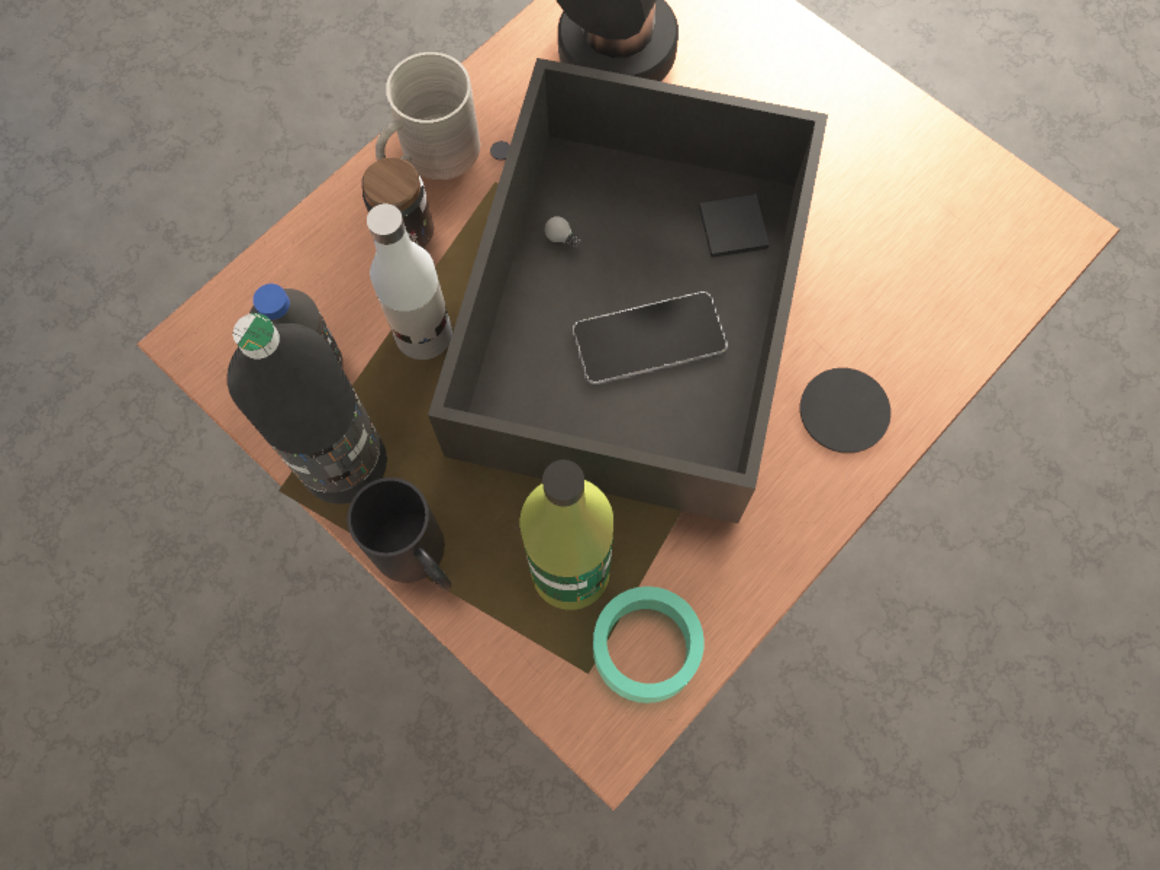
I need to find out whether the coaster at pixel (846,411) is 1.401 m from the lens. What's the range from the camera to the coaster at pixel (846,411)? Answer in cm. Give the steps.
Physical size: about 9.0 cm
Edge pixels: (801, 411), (889, 411)
Apparent size = 889 - 801 = 88 px
Focal length: about 1090 px
Depth = focal length * physical size / apparent size = 1090 * 9.0 / 88 = 111.5 cm
